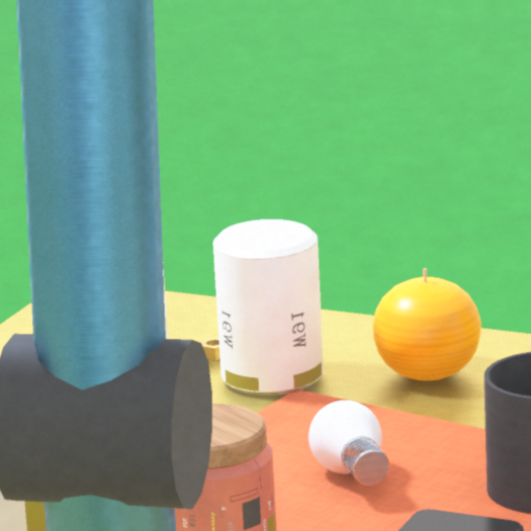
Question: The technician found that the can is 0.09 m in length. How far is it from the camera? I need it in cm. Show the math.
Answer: True size ≈ 9.0 cm (as stated)
Opposite edges: (264, 220), (274, 394)
Size in the image = sqrt((274 - 264)^2 + (394 - 220)^2) = 174 px
Focal length ≈ 3090 px
Depth = focal length * true size / size in the image = 3090 * 9.0 / 174 = 159.8 cm
